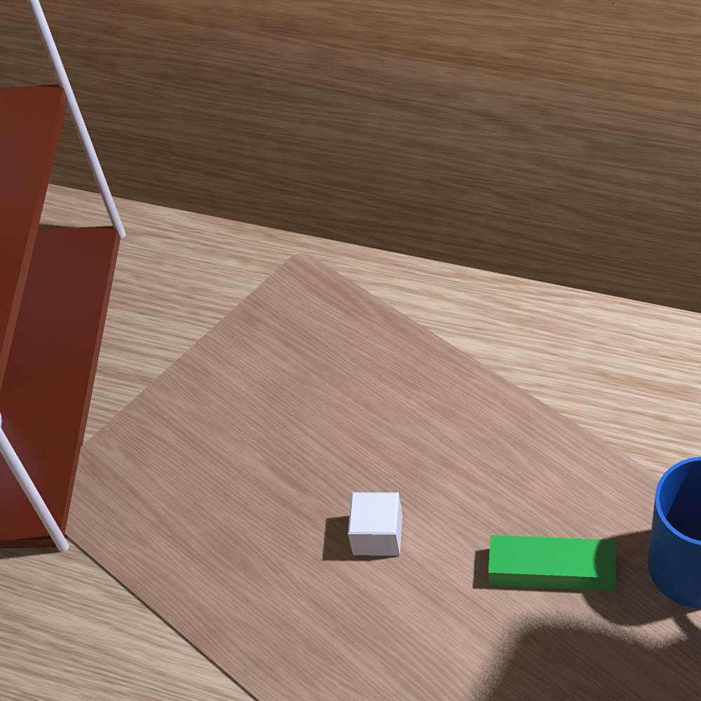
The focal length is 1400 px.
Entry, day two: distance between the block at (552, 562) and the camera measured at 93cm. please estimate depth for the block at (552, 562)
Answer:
The stated value is 93cm.
